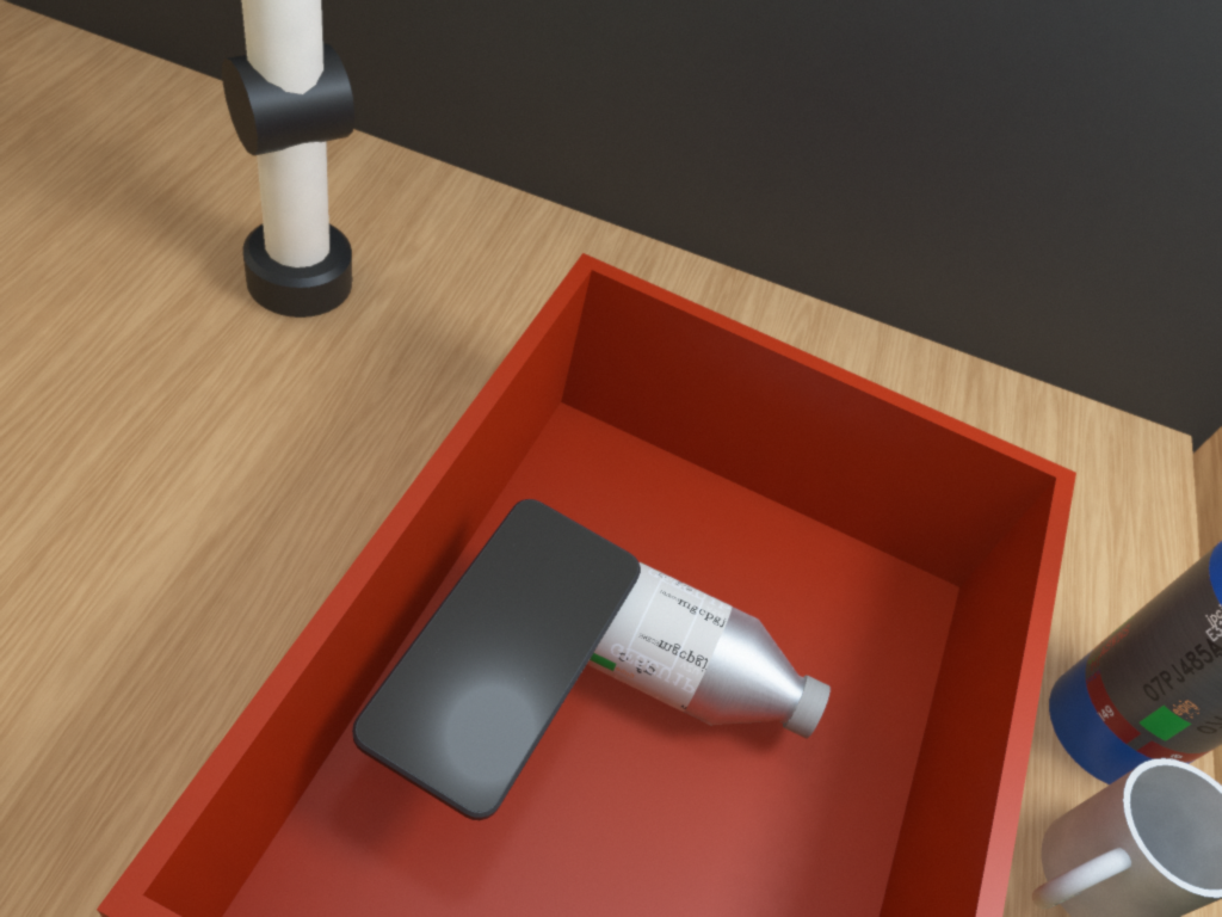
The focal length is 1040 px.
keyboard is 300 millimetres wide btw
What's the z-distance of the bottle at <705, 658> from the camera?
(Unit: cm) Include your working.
Actual size: about 5.9 cm
Edges: (691, 716), (742, 612)
Apparent size = sqrt((742 - 691)^2 + (716 - 612)^2) = 116 px
Distance = focal length * actual size / apparent size = 1040 * 5.9 / 116 = 52.9 cm
